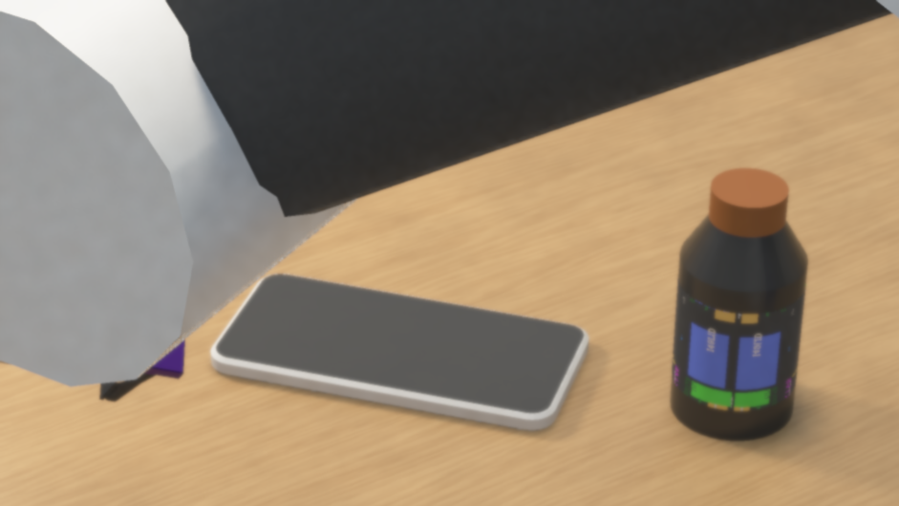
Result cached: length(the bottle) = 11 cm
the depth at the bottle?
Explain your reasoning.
True size ≈ 11.0 cm (your figure)
Opposite edges: (728, 440), (751, 169)
Apparent size = √((751 - 728)² + (440 - 169)²) = 272 px
Focal length ≈ 2410 px
Depth = focal length × true size / apparent size = 2410 × 11.0 / 272 = 97.5 cm
